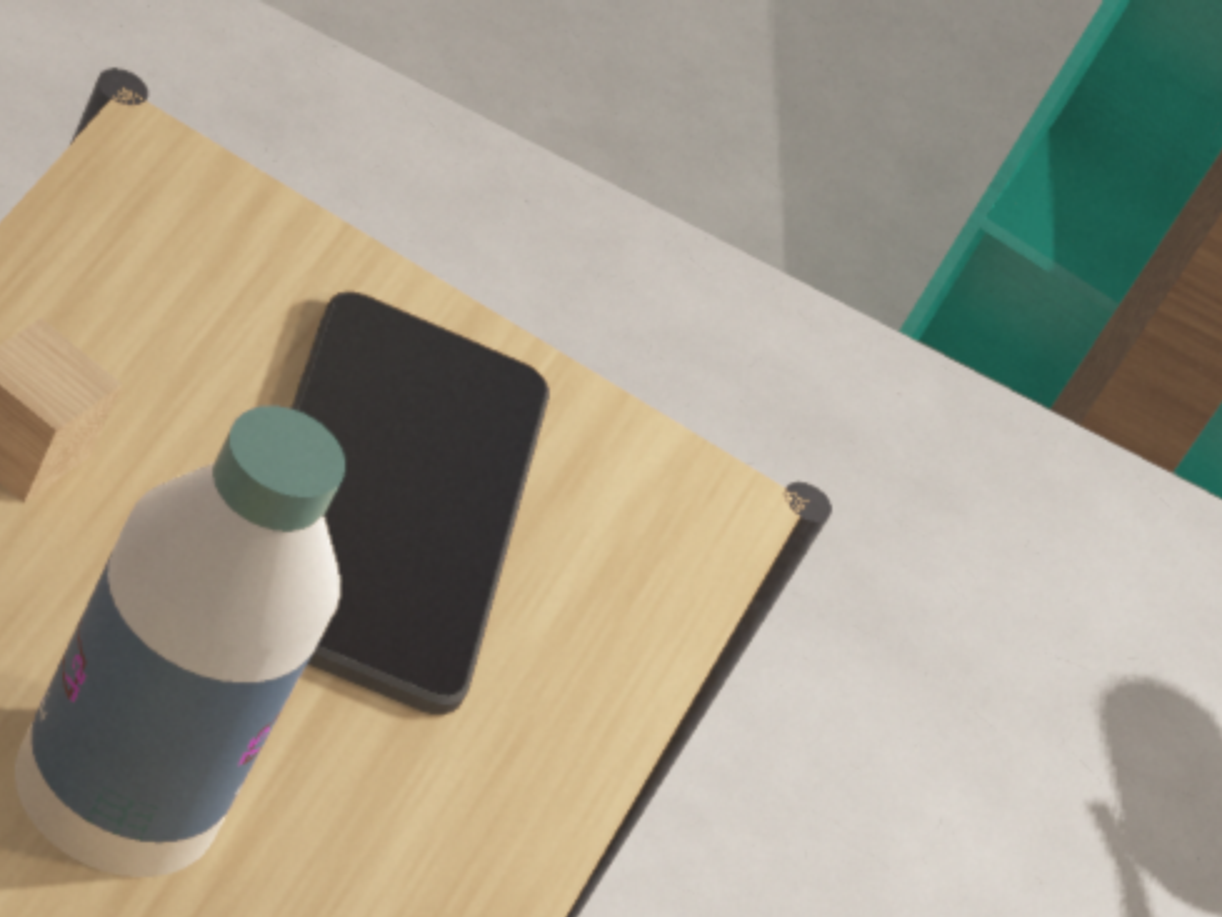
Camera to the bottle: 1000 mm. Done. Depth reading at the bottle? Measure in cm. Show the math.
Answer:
Depth ~ 100.0 cm (your figure)
Answer: 100.0 cm
